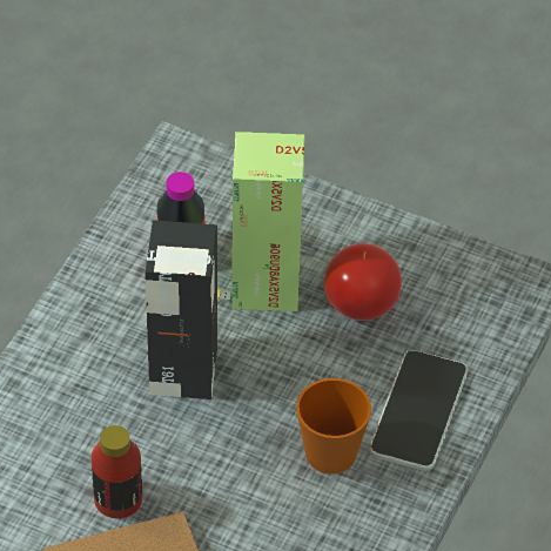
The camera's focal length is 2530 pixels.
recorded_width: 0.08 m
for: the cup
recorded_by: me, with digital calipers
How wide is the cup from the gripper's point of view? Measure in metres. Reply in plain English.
0.08 m
